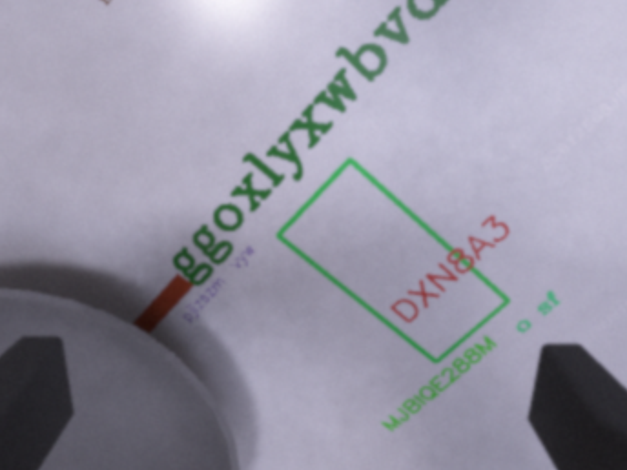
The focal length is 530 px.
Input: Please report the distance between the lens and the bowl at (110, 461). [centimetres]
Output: 23.5 centimeters
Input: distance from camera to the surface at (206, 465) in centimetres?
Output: 21.9 centimeters
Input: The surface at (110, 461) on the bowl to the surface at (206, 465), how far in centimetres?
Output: 4.8 centimeters
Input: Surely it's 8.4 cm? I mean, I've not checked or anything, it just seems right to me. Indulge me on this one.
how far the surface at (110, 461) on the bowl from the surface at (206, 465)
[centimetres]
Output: 4.8 centimeters
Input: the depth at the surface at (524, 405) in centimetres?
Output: 23.1 centimeters
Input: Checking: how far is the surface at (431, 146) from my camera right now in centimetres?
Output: 18.4 centimeters
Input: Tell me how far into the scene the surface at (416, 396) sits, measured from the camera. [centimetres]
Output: 22.8 centimeters
